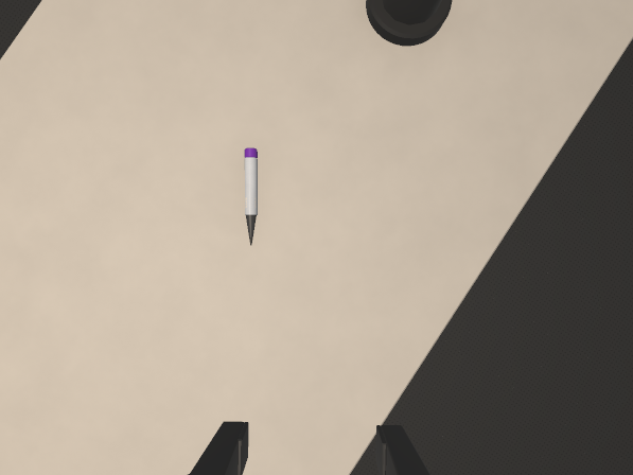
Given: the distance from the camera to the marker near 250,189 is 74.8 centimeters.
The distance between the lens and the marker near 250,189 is 74.8 centimeters.
